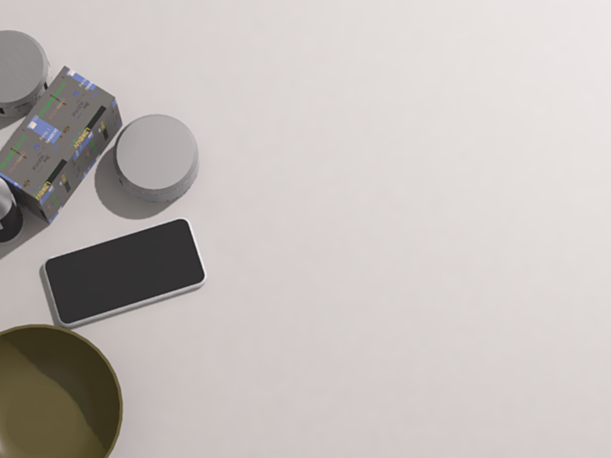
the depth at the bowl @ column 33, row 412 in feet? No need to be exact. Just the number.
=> 5
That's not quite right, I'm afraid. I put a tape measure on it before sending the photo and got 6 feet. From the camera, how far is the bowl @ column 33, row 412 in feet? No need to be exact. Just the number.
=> 6
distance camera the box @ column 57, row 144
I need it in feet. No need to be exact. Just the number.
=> 6
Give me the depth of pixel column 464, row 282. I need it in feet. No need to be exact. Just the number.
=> 6
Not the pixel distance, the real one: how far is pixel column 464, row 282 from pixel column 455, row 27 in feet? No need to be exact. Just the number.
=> 1
